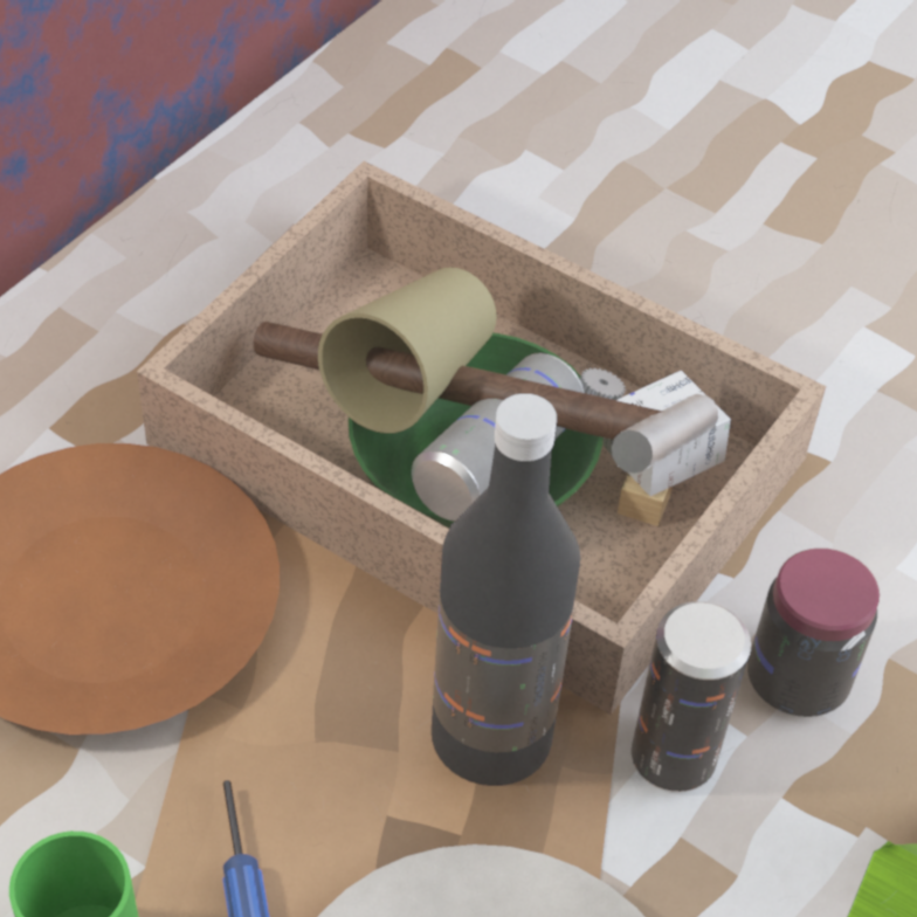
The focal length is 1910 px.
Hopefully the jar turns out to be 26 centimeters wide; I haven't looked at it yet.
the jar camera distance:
113.3 centimeters
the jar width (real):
6.4 centimeters
